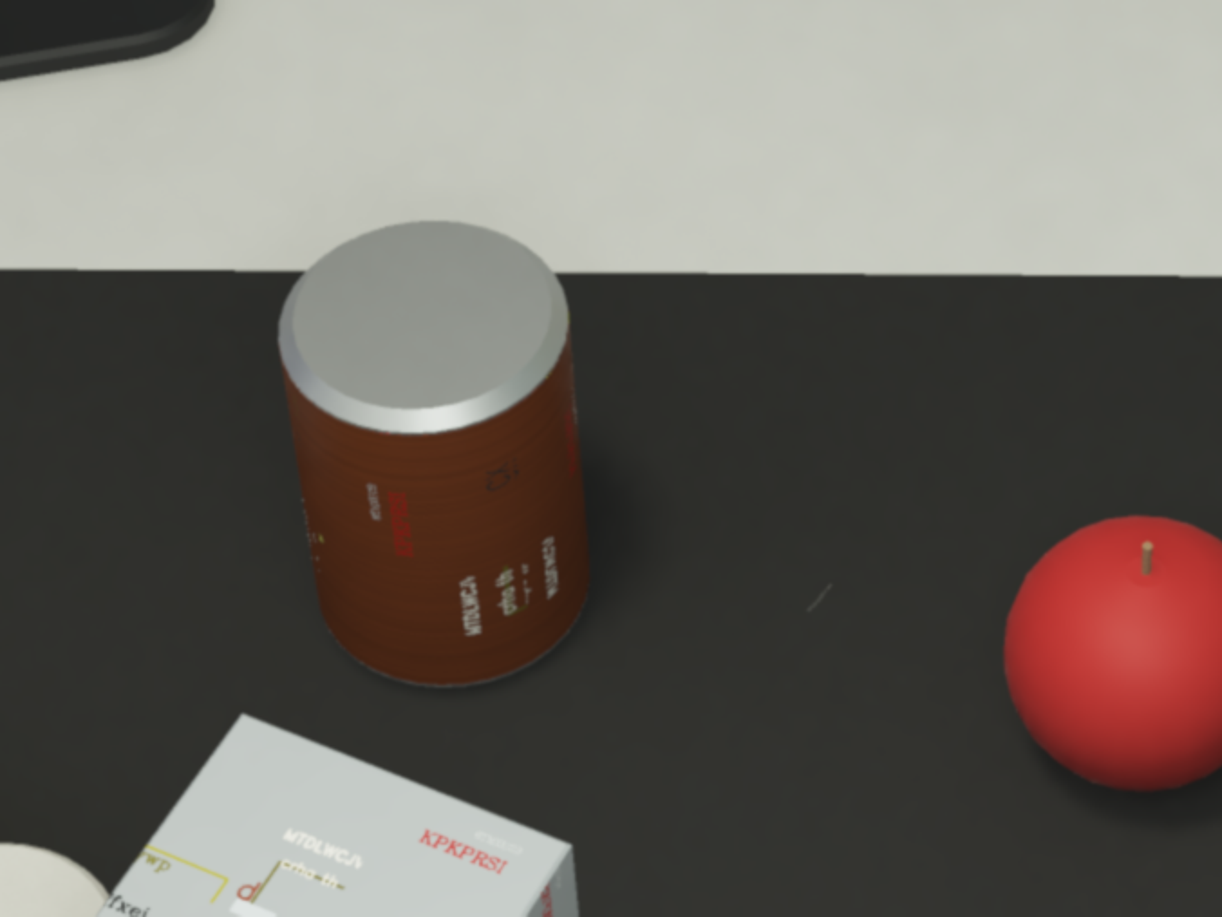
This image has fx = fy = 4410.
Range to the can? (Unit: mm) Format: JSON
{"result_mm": 1106}
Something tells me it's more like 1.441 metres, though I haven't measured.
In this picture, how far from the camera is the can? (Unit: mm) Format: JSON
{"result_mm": 1106}
